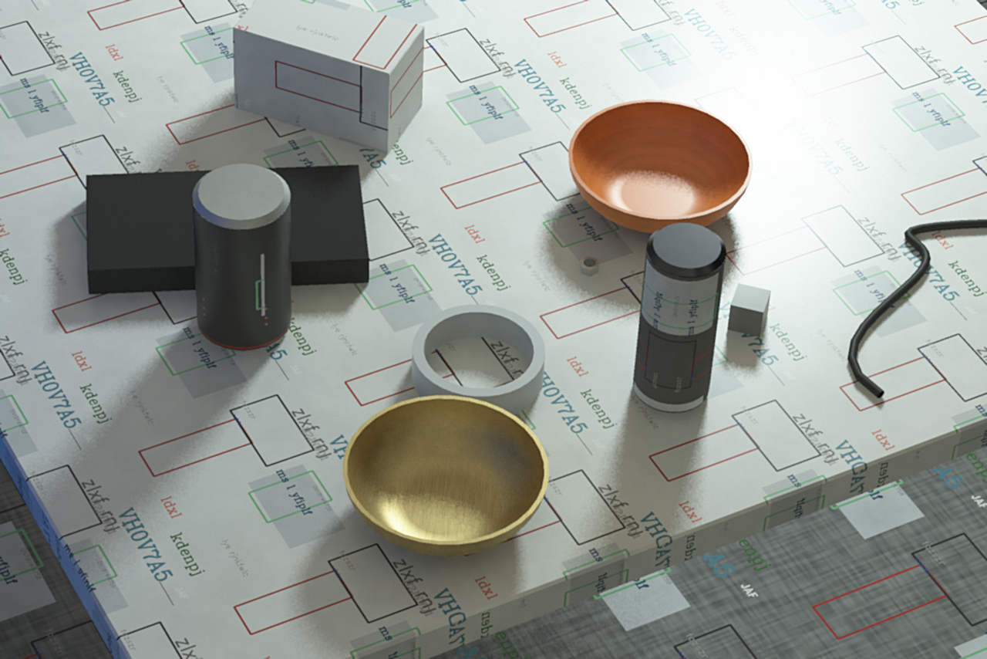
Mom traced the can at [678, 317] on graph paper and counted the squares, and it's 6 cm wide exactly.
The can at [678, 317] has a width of 6 cm.
